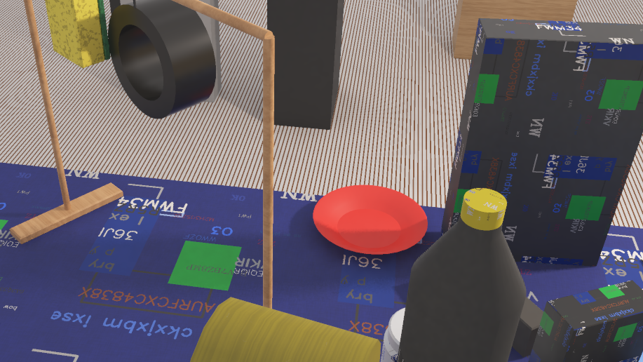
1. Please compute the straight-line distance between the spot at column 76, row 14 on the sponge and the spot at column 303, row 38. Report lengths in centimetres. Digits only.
168.4
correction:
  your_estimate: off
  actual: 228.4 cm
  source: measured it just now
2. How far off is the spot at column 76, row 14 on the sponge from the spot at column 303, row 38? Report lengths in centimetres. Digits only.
228.4
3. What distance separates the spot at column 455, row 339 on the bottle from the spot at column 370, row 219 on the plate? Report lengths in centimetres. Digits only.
63.1
